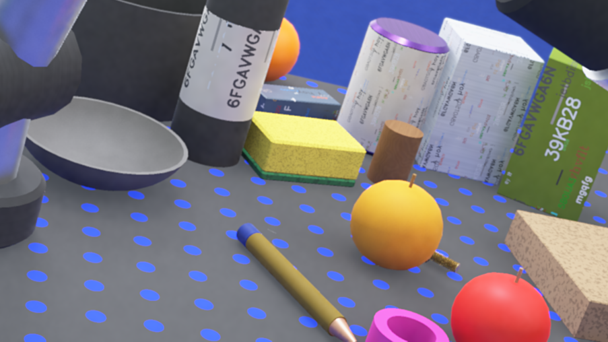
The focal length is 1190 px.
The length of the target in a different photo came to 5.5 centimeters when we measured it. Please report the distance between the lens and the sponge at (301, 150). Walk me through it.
Physical size ≈ 9.6 cm
Edge pixels: (244, 143), (362, 157)
Size in pixels = √((362 − 244)² + (157 − 143)²) = 119 px
Distance = focal length × physical size / size in pixels = 1190 × 9.6 / 119 = 96.0 cm
